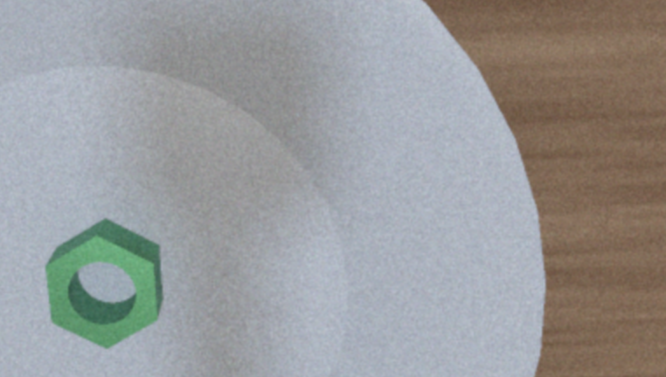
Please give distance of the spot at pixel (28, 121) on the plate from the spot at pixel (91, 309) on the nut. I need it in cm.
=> 3.6 cm
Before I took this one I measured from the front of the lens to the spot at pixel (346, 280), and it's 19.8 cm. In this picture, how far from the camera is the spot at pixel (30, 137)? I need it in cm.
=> 18.7 cm
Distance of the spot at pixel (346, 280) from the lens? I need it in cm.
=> 19.8 cm
